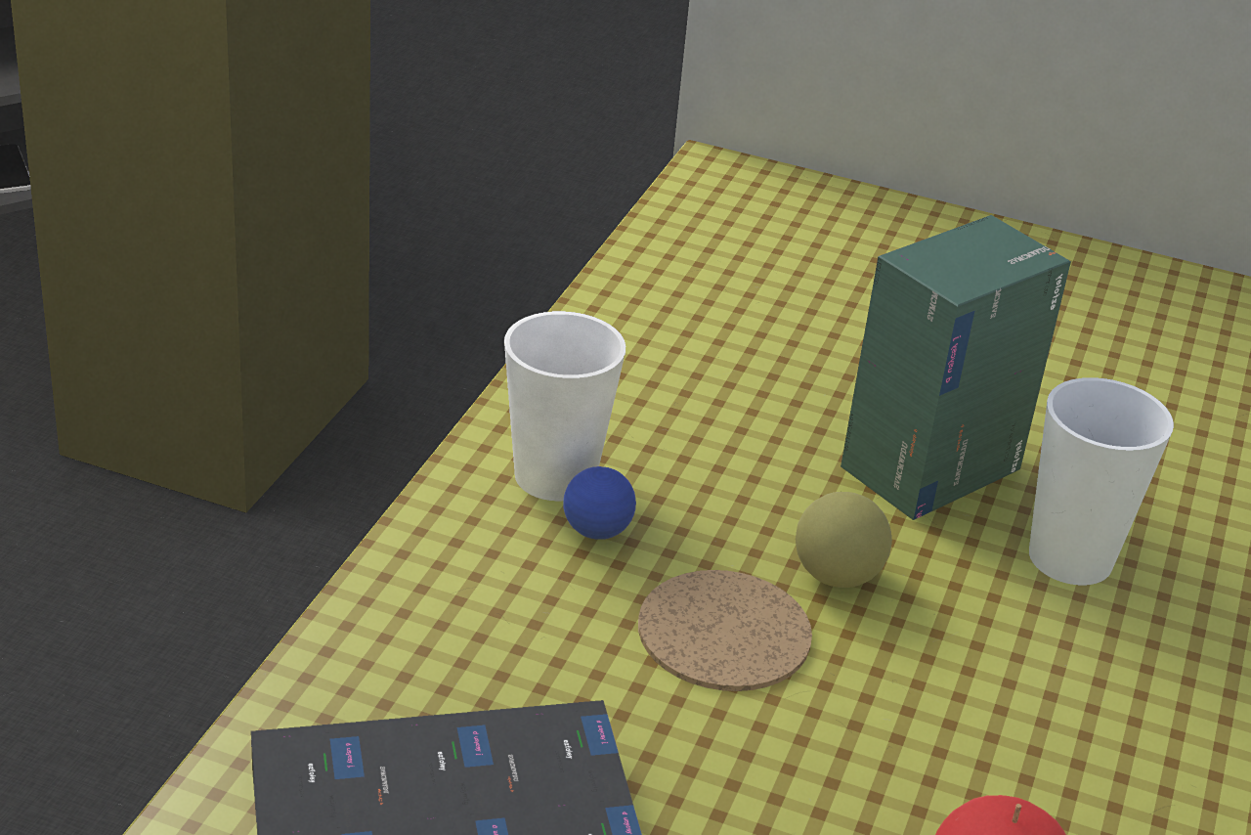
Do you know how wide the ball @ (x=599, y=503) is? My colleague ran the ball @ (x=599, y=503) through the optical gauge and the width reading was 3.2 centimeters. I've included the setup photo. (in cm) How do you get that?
True size = 3.2 cm (as stated)
There's nothing to calculate: the width is 3.2 cm.
